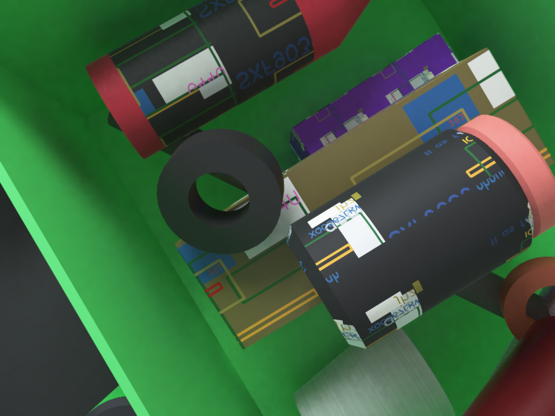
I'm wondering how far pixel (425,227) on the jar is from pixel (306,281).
9.8 cm
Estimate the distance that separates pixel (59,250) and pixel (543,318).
26.7 cm
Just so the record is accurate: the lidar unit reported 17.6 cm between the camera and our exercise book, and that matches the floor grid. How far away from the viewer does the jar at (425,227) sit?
23.5 cm
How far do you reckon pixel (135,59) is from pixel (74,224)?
9.7 cm
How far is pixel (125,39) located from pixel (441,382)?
35.2 cm
